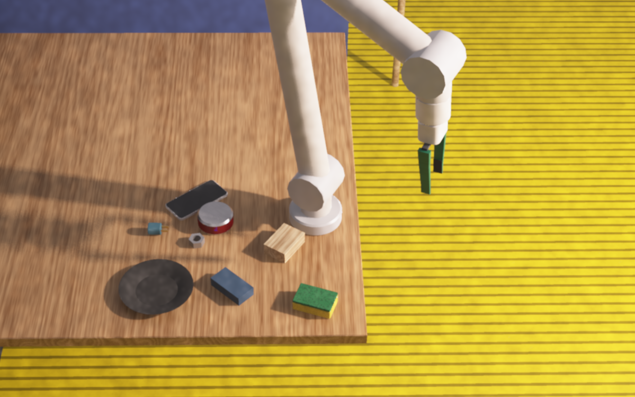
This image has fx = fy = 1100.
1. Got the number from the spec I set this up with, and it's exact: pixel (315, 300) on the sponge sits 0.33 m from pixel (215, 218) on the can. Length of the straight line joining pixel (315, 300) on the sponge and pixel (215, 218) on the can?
0.33 m
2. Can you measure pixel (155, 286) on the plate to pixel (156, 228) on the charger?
0.16 m
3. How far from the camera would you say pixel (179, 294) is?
2.34 m
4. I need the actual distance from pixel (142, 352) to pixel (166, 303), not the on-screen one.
0.96 m
